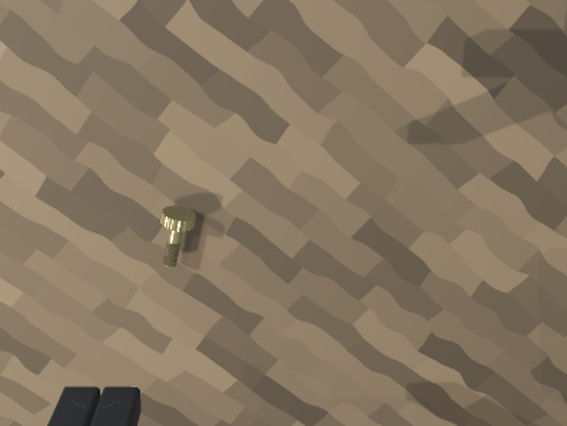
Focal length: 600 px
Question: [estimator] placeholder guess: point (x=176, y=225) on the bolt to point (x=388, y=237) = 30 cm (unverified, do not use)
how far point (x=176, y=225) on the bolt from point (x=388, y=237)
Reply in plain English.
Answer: The vector from point (x=176, y=225) on the bolt to point (x=388, y=237) has a length of 7.6 cm.

